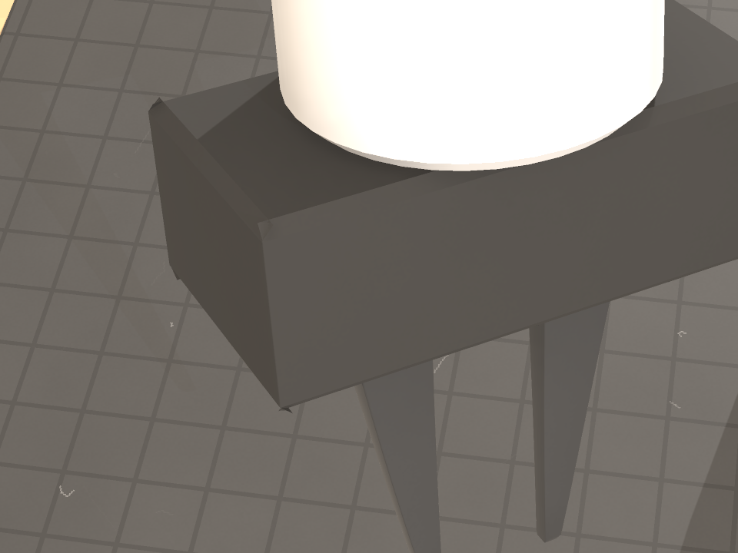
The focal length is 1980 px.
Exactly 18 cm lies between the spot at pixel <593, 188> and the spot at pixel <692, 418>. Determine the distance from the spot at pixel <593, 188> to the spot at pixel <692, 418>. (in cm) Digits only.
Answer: 18
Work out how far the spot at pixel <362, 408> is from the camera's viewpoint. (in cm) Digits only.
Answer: 33.4
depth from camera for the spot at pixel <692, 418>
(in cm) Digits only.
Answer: 46.8
